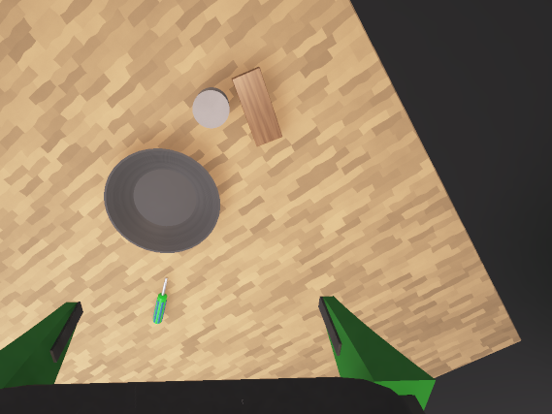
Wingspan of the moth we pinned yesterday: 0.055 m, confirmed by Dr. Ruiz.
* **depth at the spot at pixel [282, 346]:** 0.605 m.
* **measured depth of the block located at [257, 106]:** 0.392 m.
